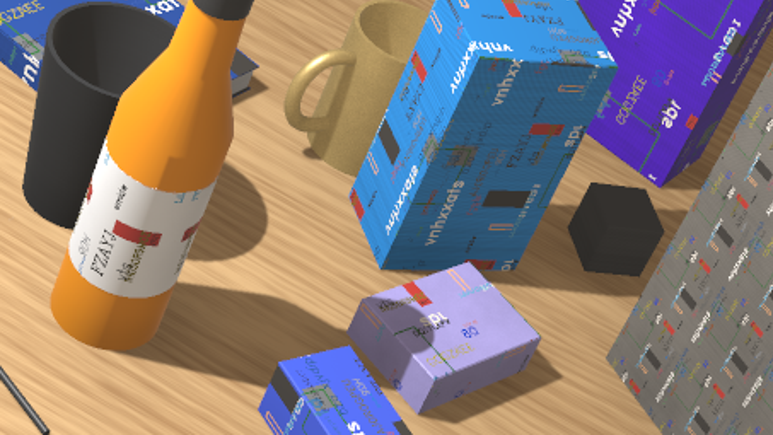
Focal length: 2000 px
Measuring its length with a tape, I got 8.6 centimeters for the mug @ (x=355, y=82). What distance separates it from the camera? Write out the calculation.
Real size = 8.6 cm, as given
Edge pixels: (314, 150), (381, 1)
Size in pixels = √((381 - 314)² + (150 - 1)²) = 163 px
Distance from the camera = focal length × real size / size in pixels = 2000 × 8.6 / 163 = 105.5 cm
